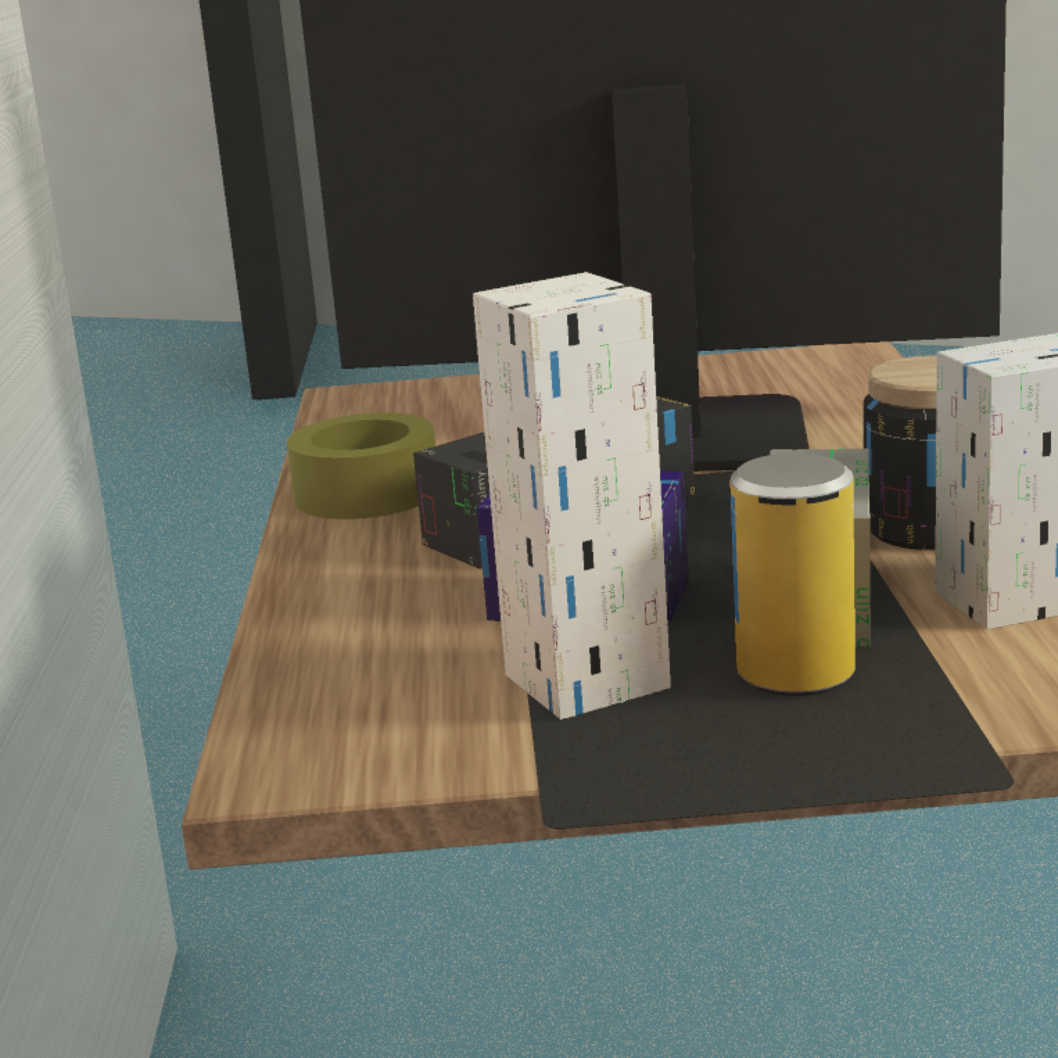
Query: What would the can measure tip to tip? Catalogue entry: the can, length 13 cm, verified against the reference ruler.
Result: 13 cm
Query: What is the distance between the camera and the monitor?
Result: 129.2 cm
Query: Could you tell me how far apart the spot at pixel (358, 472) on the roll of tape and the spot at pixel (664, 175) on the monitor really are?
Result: 31.4 cm
